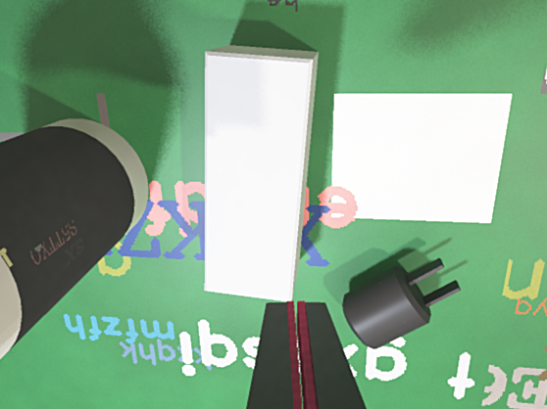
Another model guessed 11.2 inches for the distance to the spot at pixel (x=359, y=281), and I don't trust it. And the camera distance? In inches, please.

~8.3 inches

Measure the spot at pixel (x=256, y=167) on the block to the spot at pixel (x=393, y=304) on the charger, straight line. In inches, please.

~3.2 inches

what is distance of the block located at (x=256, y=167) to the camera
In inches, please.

~6.3 inches

